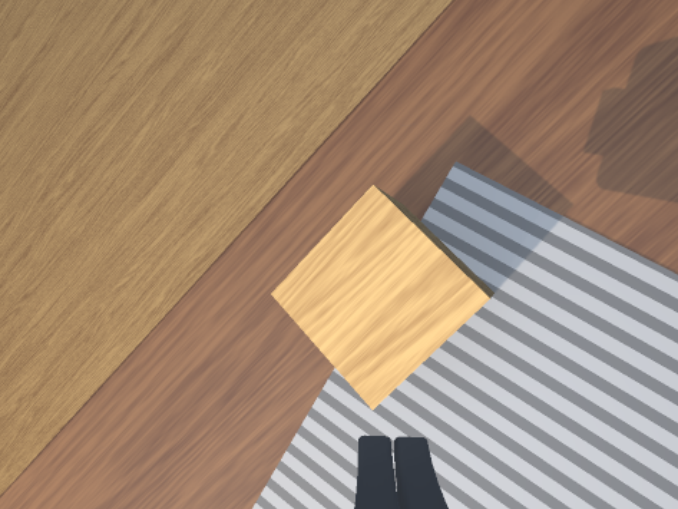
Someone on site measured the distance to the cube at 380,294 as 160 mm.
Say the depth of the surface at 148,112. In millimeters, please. 894 mm
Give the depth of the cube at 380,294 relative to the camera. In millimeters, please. 160 mm
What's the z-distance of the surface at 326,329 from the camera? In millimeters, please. 165 mm
